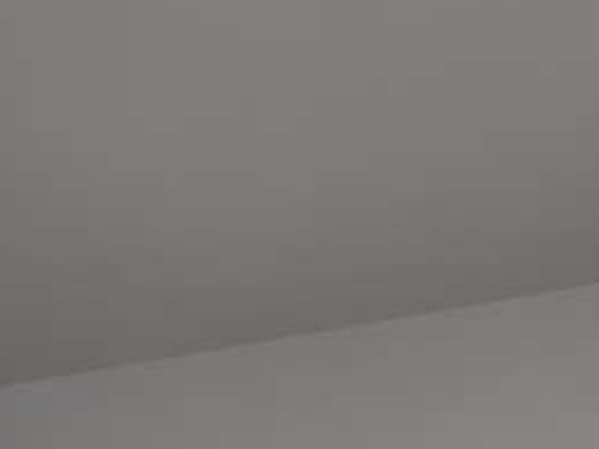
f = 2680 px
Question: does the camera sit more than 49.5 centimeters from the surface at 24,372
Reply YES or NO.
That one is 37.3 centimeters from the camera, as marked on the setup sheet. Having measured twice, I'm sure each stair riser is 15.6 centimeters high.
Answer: NO

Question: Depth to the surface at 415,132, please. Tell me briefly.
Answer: That's 35.2 centimeters.

